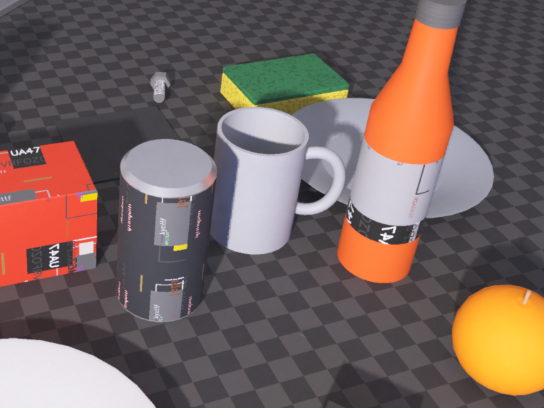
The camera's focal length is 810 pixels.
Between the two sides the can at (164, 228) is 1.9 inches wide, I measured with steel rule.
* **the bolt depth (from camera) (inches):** 25.9
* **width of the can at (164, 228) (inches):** 1.9
